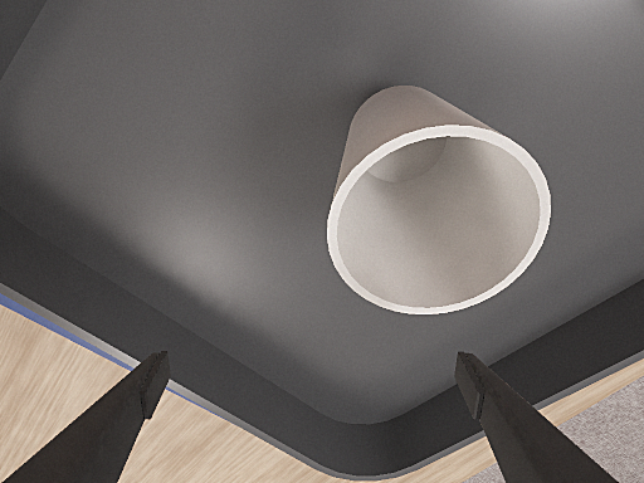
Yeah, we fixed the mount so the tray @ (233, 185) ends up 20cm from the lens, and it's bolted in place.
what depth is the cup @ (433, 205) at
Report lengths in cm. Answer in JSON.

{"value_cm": 17.6}

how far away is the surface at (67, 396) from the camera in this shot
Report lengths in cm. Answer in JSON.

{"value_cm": 28.6}

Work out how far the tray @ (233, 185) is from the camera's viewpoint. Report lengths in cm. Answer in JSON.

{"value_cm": 20}

